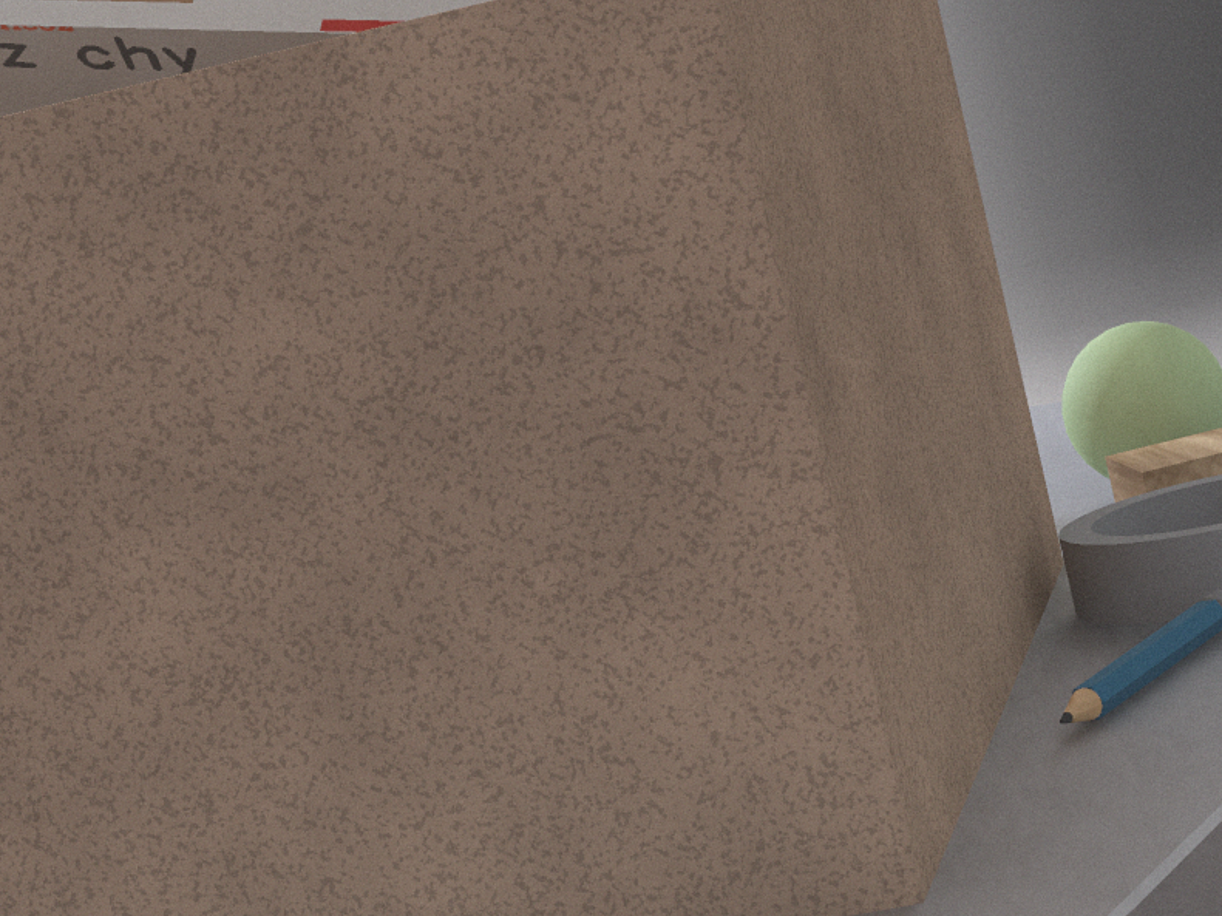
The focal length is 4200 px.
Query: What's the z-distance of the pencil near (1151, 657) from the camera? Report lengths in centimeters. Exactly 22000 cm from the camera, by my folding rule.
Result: About 112.2 cm, going by the photo. Is 22000 cm a typo?
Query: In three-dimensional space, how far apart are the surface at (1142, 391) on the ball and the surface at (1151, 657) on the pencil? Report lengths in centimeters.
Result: 29.8 cm.
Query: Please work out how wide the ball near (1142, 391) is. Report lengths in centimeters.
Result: 5.5 cm.
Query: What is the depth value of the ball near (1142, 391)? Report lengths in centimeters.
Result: 140.7 cm.
